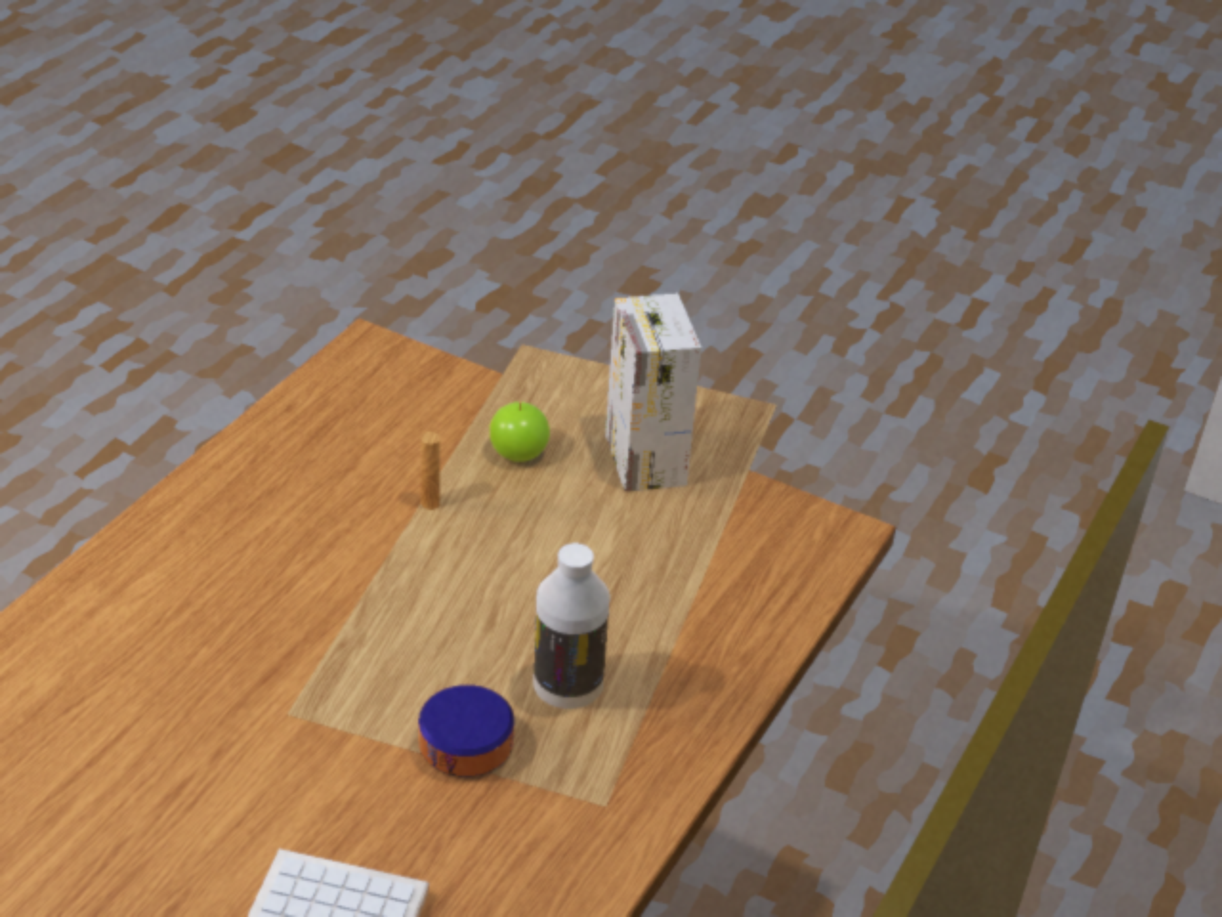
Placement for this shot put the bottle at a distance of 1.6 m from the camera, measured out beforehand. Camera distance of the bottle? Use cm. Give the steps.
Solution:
Distance = 160.0 cm (as stated)
So the depth is 160.0 cm.
